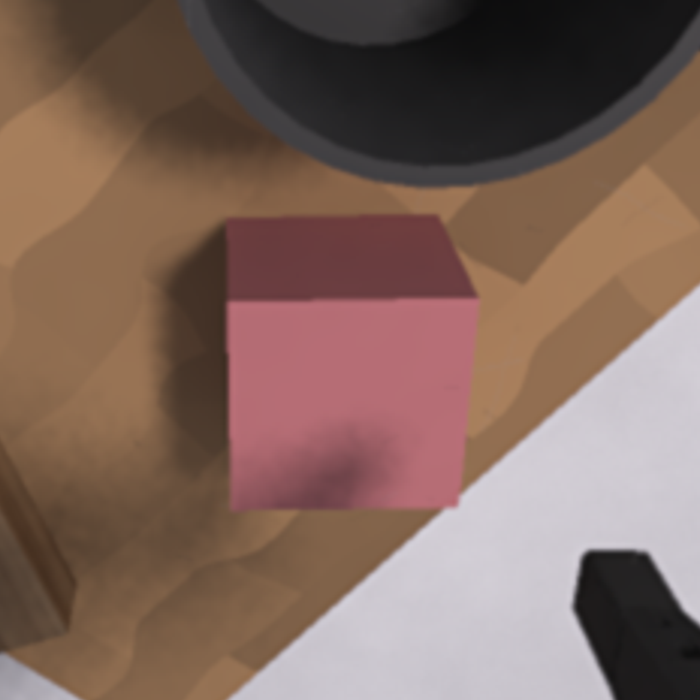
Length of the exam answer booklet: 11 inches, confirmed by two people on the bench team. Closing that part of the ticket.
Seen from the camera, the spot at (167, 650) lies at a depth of 11.5 inches.
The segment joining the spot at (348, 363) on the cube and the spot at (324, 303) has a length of 0.5 inches.
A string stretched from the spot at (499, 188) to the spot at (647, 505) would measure 3.7 inches.
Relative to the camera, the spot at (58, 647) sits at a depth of 11.4 inches.
